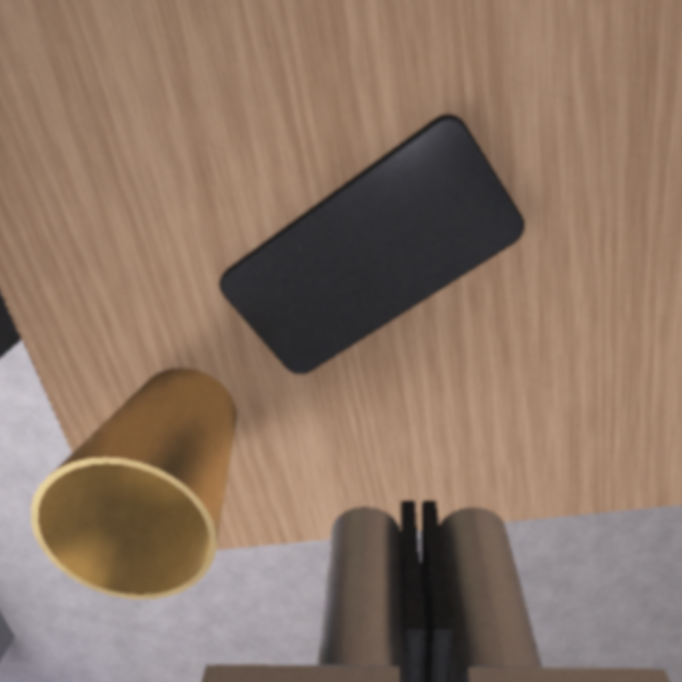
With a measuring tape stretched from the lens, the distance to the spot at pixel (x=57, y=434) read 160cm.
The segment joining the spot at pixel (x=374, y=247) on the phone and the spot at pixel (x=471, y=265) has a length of 5cm.
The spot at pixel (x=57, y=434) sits 160cm from the camera.
